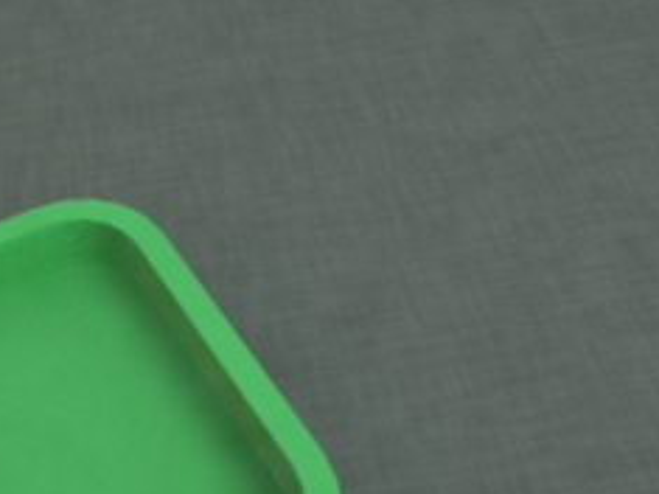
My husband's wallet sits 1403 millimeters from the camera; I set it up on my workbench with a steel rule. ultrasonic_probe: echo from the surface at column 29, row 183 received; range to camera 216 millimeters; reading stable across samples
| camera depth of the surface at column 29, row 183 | 216 millimeters |
